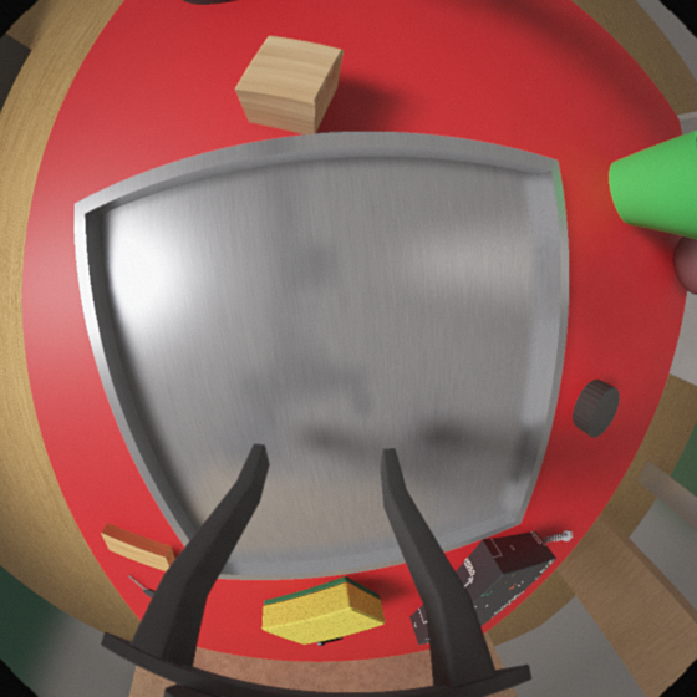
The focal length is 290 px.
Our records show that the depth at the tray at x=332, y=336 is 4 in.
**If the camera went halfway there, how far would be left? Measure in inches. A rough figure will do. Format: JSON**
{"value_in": 2}

